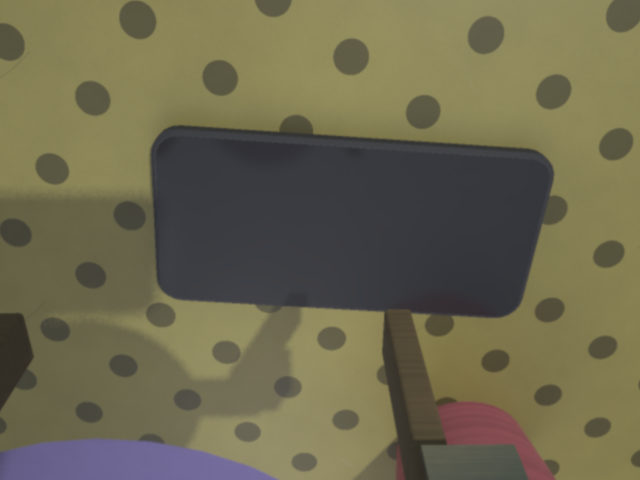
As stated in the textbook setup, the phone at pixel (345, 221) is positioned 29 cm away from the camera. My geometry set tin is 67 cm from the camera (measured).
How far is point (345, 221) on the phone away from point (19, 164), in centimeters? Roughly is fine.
around 15 cm
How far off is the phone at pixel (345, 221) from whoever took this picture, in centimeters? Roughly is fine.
29 cm
